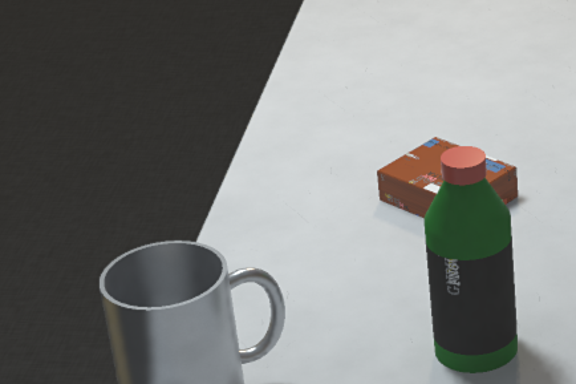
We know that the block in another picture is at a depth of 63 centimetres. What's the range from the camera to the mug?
In camera coordinates, the mug has a depth of 117 centimetres.
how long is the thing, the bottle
The overall length of the bottle works out to 16.2 centimetres.
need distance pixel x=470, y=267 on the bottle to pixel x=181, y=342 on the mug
Pixel x=470, y=267 on the bottle and pixel x=181, y=342 on the mug are 19.6 centimetres apart.
